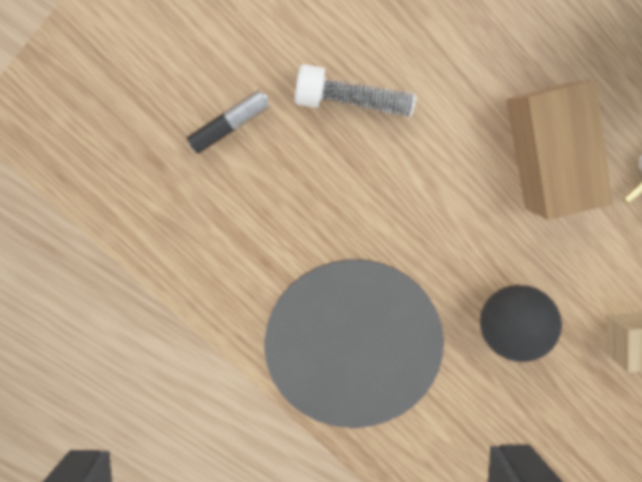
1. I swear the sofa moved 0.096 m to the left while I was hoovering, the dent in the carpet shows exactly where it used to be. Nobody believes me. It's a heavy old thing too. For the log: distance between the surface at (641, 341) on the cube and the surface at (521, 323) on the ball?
0.07 m
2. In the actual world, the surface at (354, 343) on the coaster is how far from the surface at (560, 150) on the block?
0.142 m
